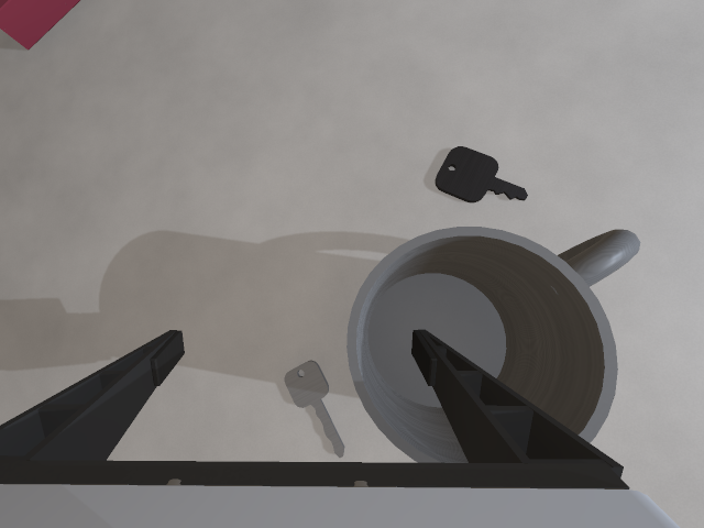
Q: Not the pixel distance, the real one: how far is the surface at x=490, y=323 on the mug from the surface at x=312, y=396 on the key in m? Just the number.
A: 0.097
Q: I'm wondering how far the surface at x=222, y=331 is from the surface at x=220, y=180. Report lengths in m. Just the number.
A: 0.096
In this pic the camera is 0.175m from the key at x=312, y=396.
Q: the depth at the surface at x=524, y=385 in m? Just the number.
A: 0.14
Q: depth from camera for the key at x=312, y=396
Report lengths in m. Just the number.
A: 0.175
